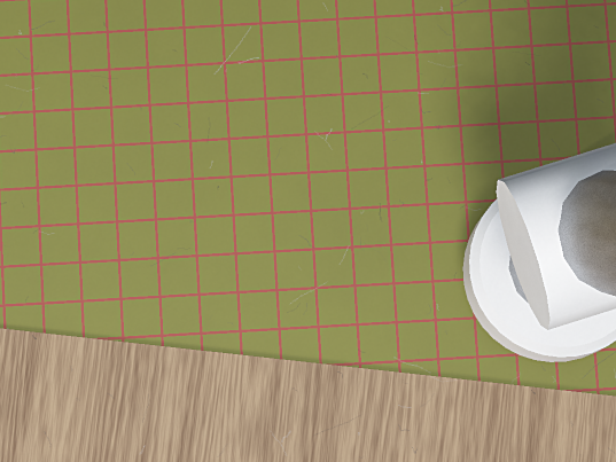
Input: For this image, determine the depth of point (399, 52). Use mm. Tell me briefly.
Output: Point (399, 52) has a depth from the camera of 1087 millimeters.
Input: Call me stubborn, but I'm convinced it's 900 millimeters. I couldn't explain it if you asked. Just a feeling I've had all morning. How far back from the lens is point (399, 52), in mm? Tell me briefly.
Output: In camera coordinates, point (399, 52) has a depth of 1087 millimeters.
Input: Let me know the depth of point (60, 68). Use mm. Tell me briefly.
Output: The camera sees point (60, 68) at a depth of 1080 millimeters.
